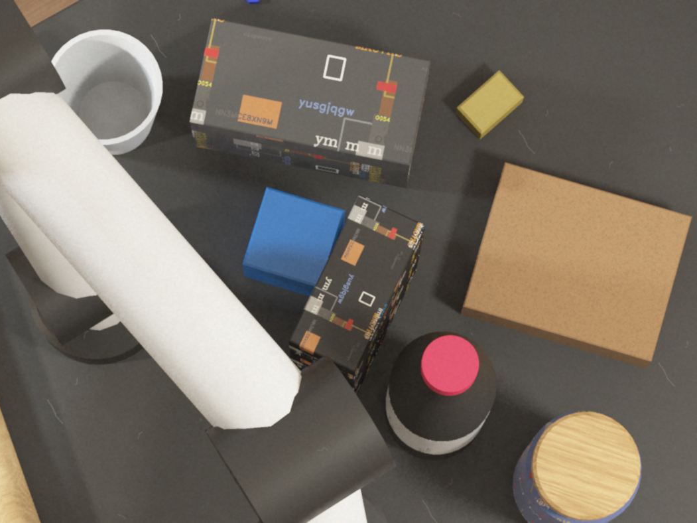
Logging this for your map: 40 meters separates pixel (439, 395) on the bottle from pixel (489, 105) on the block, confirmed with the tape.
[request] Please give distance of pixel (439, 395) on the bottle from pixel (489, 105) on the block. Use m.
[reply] Roughly 0.28 meters. The 40 meters figure must have the wrong number or unit.
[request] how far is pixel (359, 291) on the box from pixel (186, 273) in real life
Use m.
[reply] Around 0.28 meters
